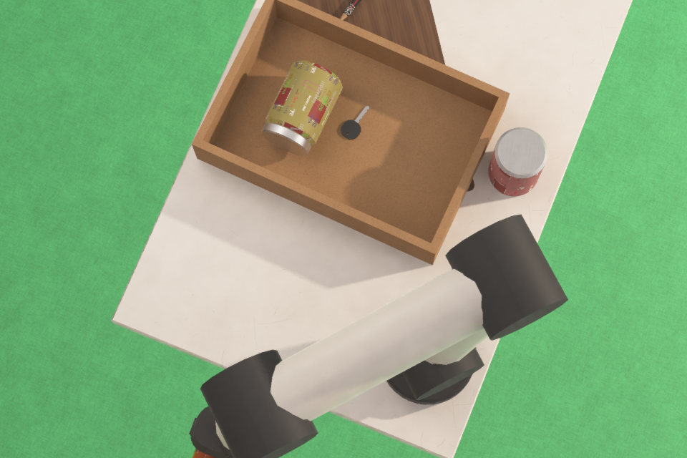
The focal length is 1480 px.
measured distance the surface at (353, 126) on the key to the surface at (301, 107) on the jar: 0.3 ft
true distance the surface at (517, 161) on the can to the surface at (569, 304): 3.2 ft
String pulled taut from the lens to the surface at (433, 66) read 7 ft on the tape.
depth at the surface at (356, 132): 7.2 ft
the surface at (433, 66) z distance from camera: 7 ft
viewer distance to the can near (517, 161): 6.8 ft
